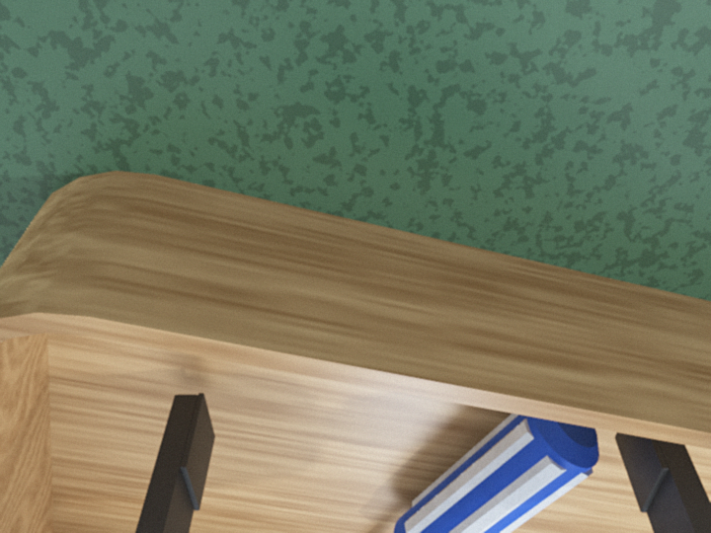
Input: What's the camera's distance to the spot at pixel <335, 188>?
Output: about 115 mm
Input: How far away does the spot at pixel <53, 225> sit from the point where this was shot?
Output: about 101 mm
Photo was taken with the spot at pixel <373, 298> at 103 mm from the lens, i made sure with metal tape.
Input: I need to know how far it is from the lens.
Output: 103 mm
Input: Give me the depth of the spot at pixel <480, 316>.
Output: about 107 mm
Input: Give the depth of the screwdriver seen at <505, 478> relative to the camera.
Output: about 139 mm
